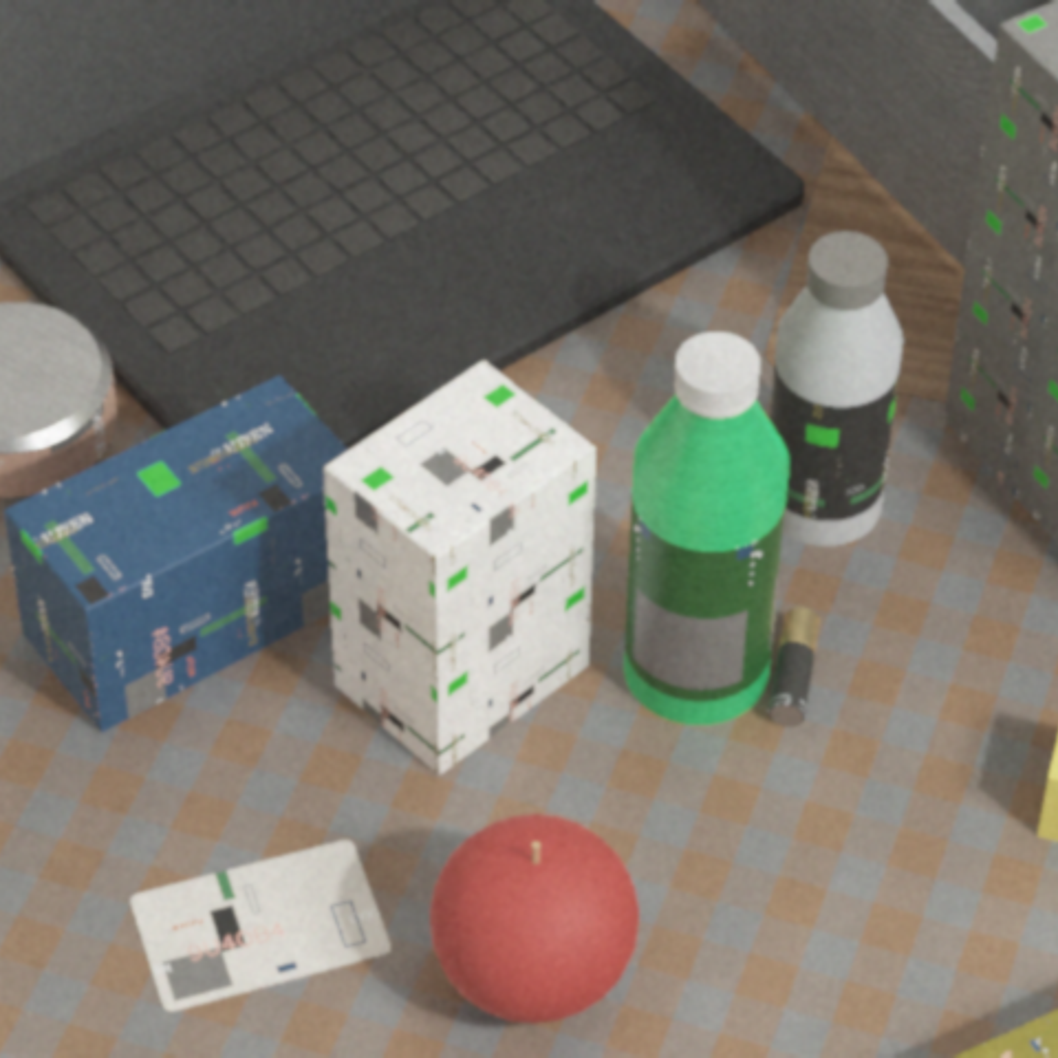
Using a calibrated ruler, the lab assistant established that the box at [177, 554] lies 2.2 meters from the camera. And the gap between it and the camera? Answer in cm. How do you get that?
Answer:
Distance = 220.0 cm (from the question)
No estimate is needed, so the answer is 220.0 cm.
